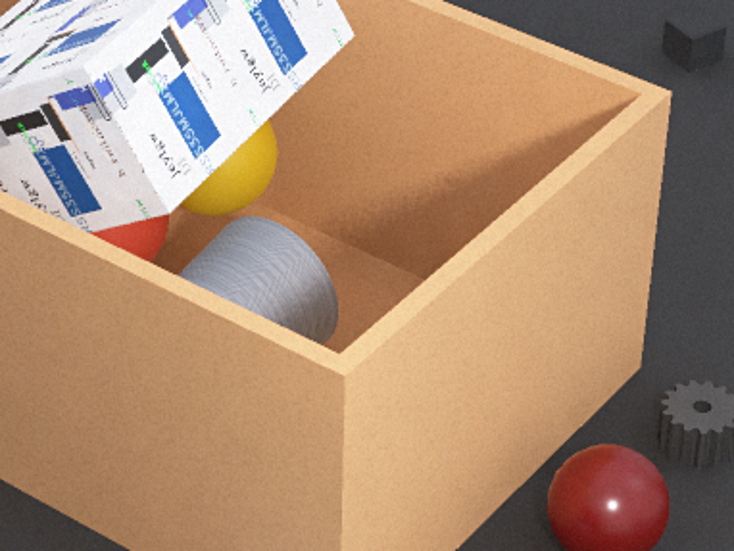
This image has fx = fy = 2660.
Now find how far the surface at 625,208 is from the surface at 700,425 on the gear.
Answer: approximately 11.5 centimetres
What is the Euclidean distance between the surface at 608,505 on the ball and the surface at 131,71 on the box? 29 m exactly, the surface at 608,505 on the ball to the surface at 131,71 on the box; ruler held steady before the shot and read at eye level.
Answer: Roughly 29.1 centimetres. The 29 m figure must have the wrong number or unit.
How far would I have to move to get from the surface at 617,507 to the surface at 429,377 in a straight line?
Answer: approximately 11.9 centimetres
